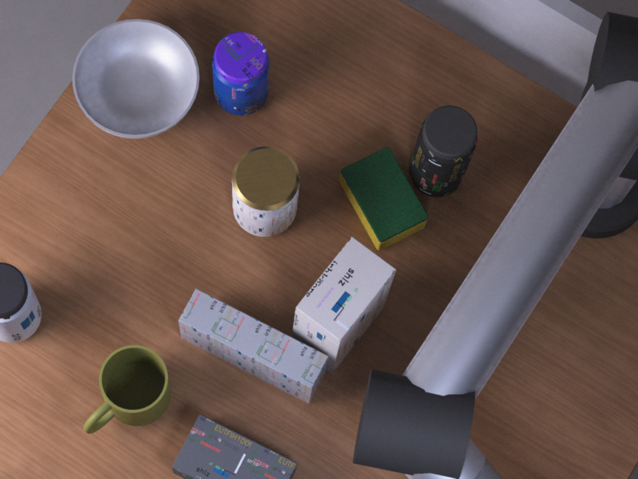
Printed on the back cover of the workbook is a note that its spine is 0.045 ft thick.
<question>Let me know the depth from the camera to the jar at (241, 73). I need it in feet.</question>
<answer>6.1 ft</answer>
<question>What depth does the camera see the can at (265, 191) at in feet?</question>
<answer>6 ft</answer>
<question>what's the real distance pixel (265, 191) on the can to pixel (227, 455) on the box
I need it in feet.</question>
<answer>0.9 ft</answer>
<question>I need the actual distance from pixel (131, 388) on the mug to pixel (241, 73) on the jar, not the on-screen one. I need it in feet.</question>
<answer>1.2 ft</answer>
